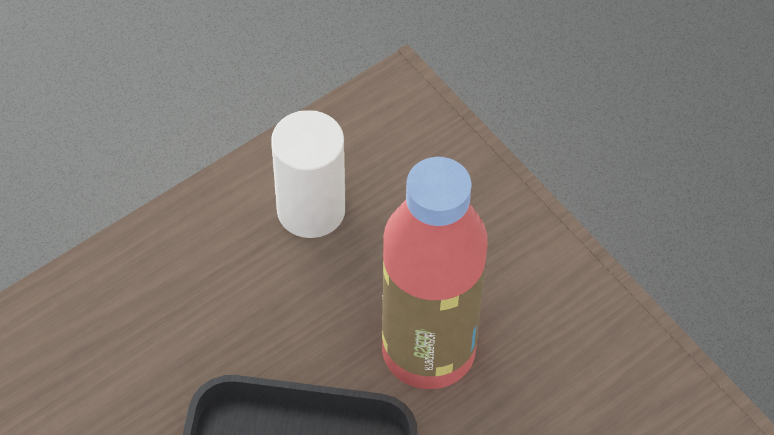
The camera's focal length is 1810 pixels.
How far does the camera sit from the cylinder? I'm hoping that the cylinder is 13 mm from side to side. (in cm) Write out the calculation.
Real size ≈ 3.8 cm
Endpoints: (274, 175), (344, 173)
Size in pixels = √((344 - 274)² + (175 - 173)²) = 70 px
Depth = focal length × real size / size in pixels = 1810 × 3.8 / 70 = 98.3 cm
